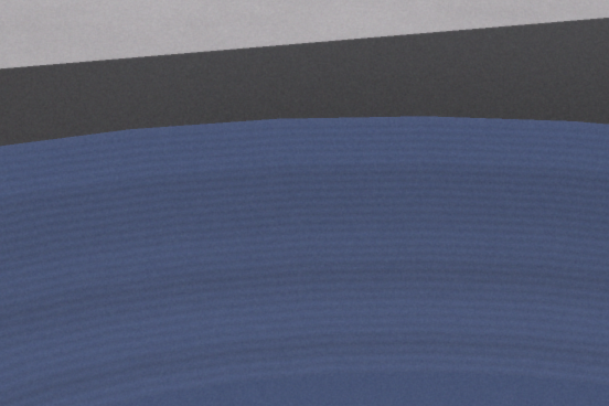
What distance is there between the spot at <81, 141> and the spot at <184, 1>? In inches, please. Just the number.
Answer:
5.6
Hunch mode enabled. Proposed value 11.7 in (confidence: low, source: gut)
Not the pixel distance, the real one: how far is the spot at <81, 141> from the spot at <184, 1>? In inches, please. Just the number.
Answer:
5.6
